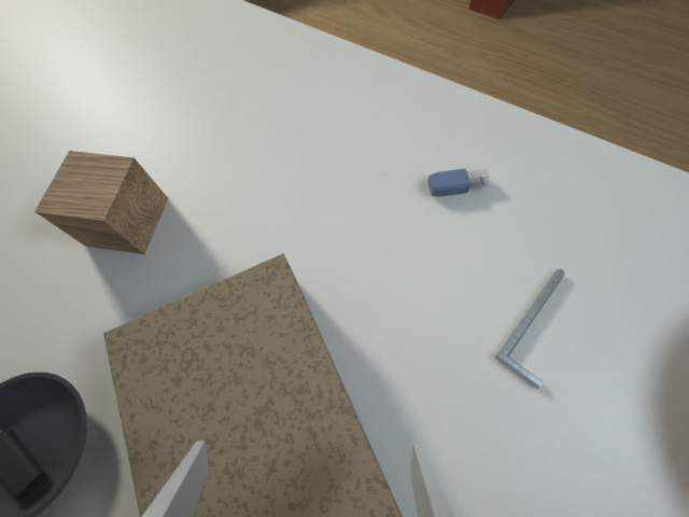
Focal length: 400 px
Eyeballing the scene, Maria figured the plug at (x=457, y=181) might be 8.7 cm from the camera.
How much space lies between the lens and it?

29.8 cm

